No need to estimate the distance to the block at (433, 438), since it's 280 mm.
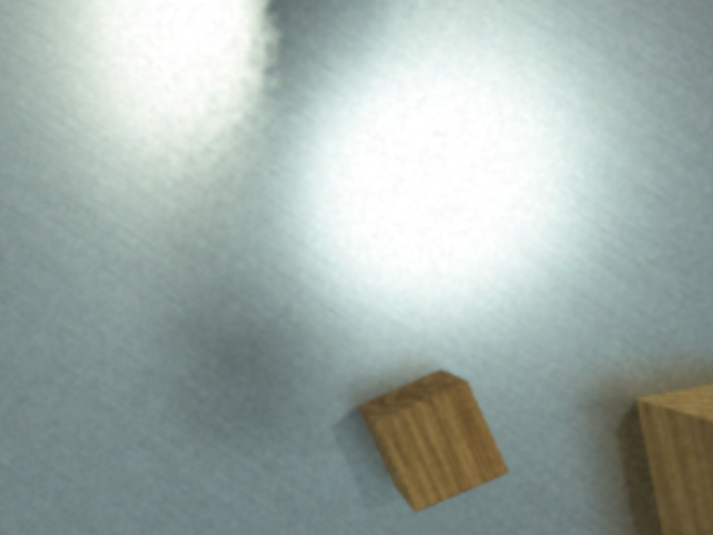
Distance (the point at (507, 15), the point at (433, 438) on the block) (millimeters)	177
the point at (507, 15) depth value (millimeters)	327
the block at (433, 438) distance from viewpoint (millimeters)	280
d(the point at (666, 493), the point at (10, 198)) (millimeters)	299
